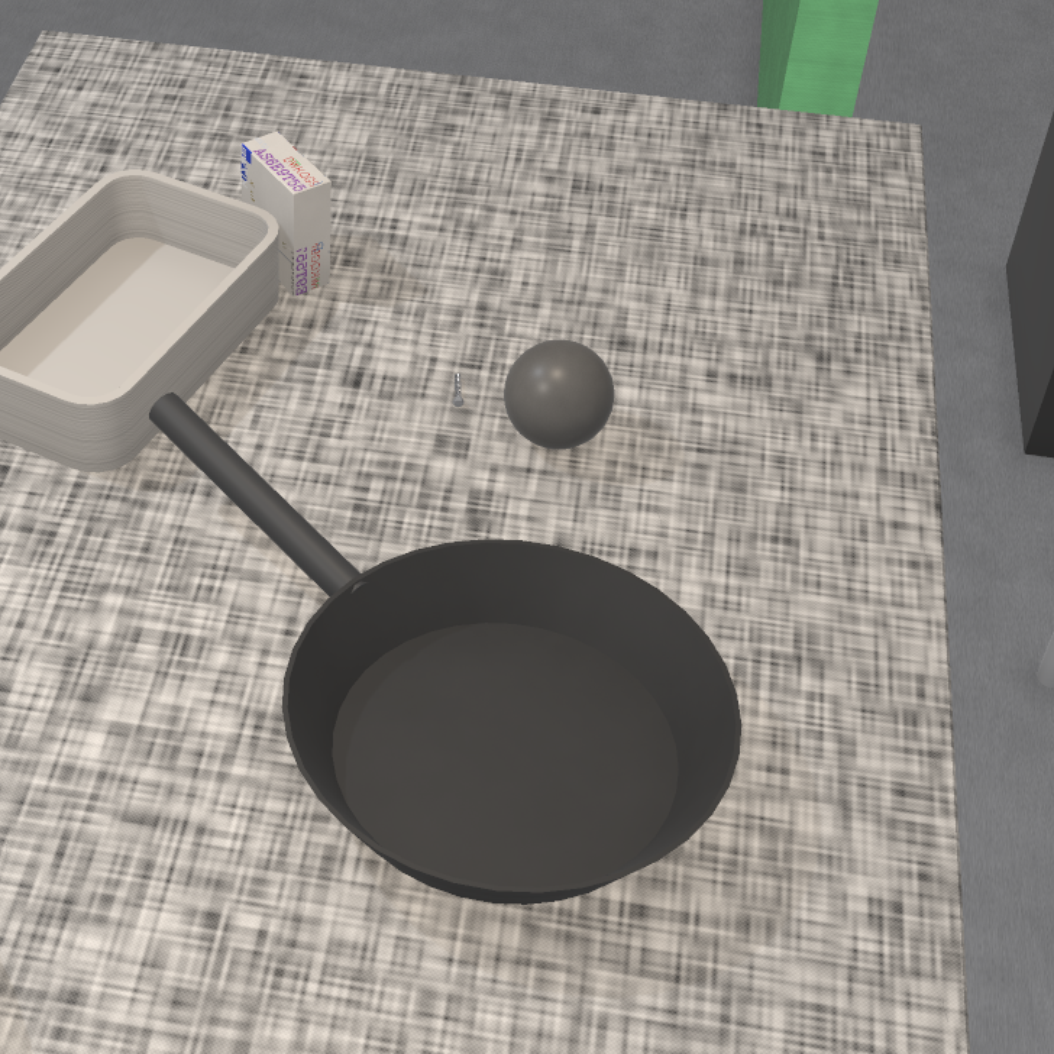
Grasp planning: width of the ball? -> Around 6.7 cm
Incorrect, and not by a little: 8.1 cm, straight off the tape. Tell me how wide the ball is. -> 8.1 cm
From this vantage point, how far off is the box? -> Around 158.7 cm
